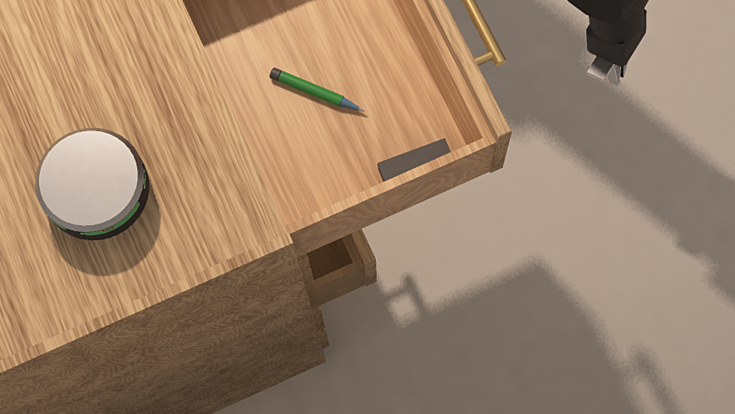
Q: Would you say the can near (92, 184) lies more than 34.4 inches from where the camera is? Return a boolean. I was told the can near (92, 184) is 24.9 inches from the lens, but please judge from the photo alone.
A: true
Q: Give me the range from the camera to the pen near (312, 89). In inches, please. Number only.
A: 49.4
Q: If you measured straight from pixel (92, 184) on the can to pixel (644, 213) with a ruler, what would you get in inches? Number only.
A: 32.6
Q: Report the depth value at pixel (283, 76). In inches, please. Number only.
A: 49.5
